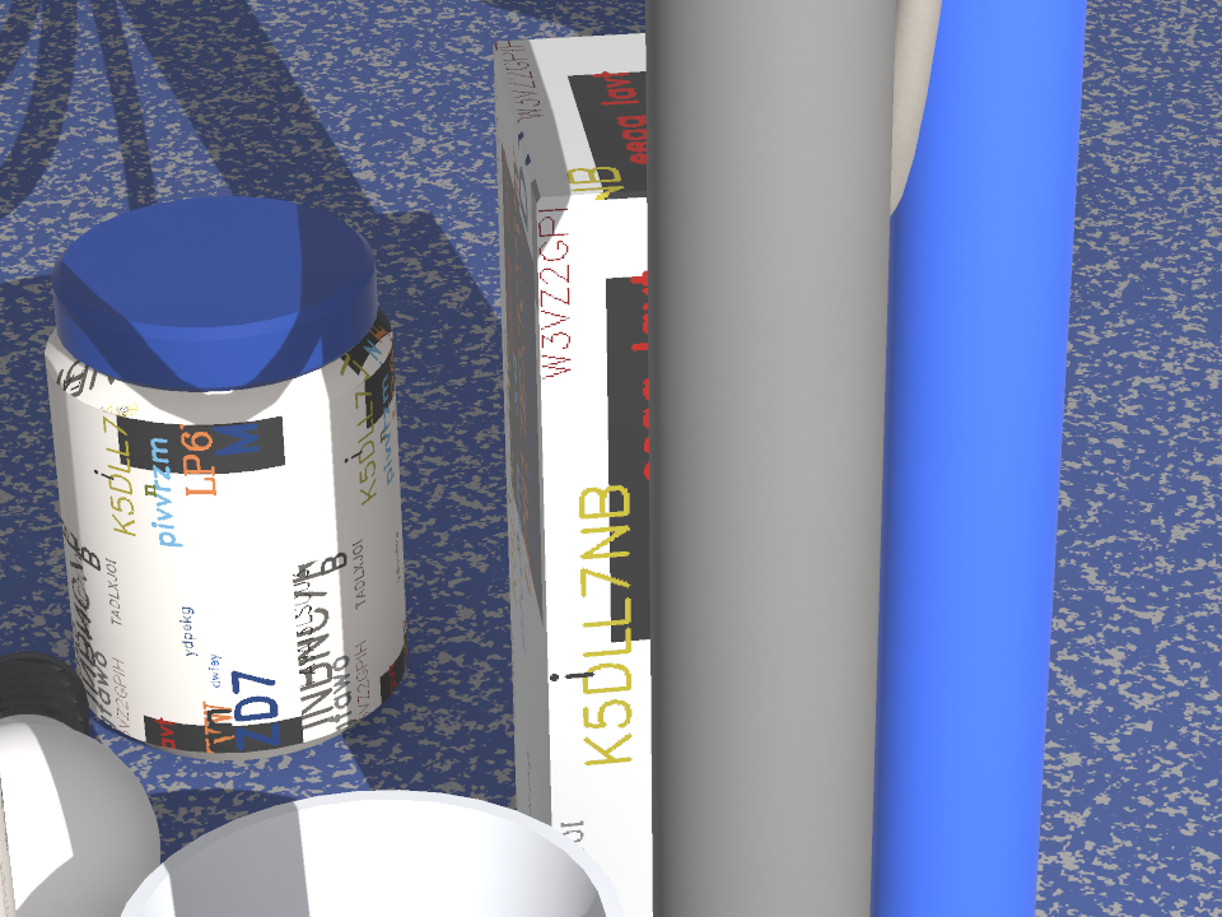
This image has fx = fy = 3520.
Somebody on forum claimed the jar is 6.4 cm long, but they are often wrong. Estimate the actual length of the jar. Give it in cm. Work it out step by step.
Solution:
Distance ≈ 77.1 cm
Edge pixels: (204, 198), (260, 758)
Size in the image = √((260 − 204)² + (758 − 198)²) = 563 px
Real size = distance × size in the image ÷ focal length = 77.1 × 563 ÷ 3520 = 12.3 cm
